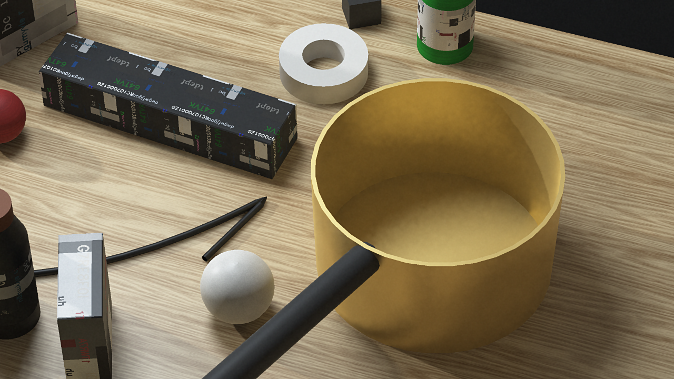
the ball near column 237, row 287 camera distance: 1.5m
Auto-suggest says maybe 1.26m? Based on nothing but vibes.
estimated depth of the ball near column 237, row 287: 1.5m
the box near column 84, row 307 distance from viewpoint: 1.45m
